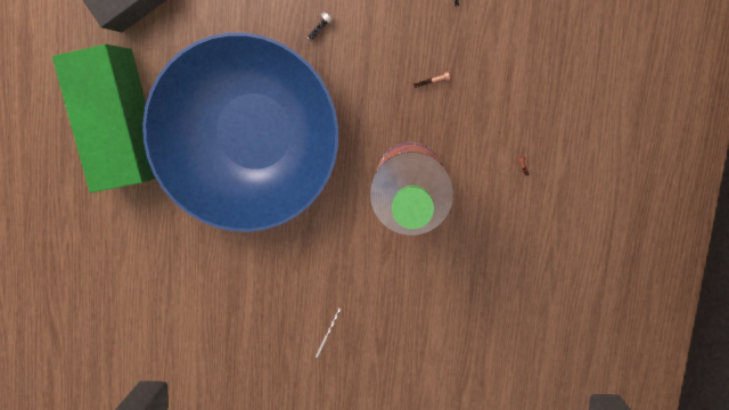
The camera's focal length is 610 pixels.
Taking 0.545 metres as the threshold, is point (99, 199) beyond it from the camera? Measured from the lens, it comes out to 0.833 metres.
yes
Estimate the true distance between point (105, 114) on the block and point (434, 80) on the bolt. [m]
roughly 0.405 metres
